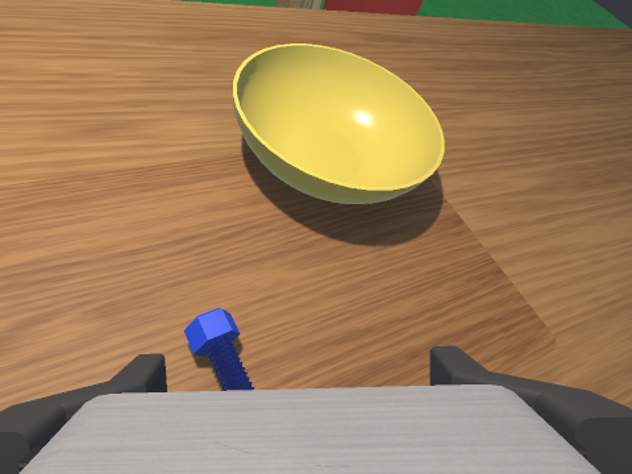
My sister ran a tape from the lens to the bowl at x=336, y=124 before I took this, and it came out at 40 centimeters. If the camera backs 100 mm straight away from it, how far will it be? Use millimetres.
500 mm
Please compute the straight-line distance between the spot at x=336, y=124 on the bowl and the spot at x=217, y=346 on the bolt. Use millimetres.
about 252 mm
